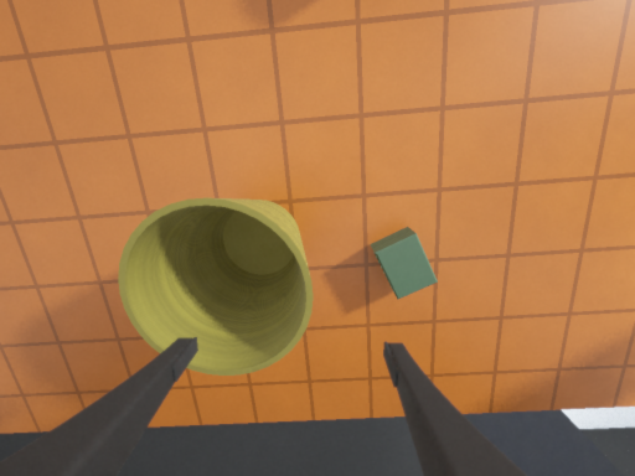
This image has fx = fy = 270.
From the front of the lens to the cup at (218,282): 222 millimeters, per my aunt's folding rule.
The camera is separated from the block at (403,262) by 225 millimeters.
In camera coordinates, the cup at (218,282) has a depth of 222 millimeters.
